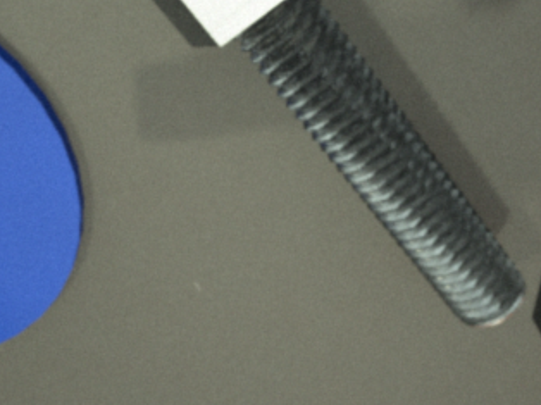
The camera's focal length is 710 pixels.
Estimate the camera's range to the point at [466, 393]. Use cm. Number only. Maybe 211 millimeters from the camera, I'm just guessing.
18.1
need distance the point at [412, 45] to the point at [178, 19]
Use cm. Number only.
4.6
